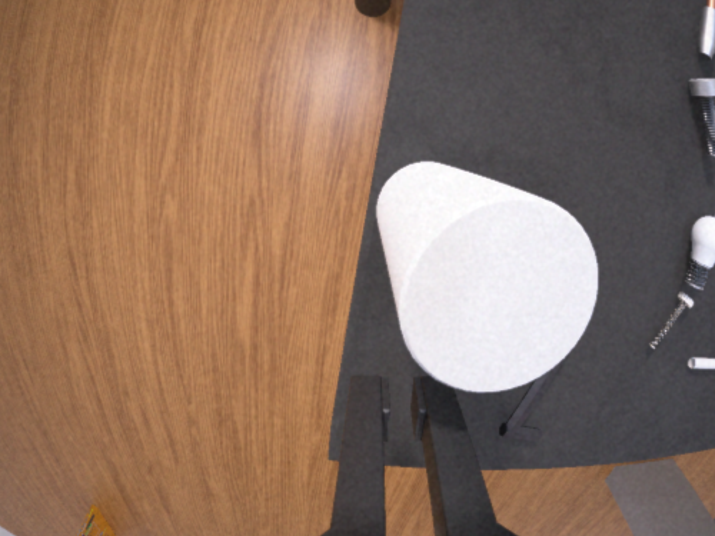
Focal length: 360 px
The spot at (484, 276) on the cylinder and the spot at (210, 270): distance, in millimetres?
1057 mm
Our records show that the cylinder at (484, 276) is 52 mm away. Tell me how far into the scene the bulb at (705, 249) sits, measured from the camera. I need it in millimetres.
111 mm
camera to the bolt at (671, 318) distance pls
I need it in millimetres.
134 mm
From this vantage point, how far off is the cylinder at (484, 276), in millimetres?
52 mm
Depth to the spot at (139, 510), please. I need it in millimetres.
1508 mm
